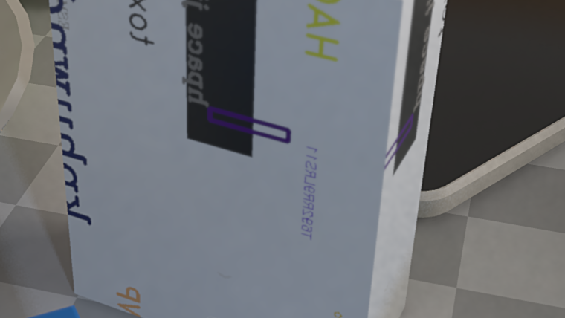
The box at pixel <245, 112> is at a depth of 20 centimeters.
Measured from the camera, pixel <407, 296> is 25 centimeters away.
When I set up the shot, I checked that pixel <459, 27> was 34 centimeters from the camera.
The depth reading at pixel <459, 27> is 34 centimeters.
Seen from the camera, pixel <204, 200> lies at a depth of 22 centimeters.
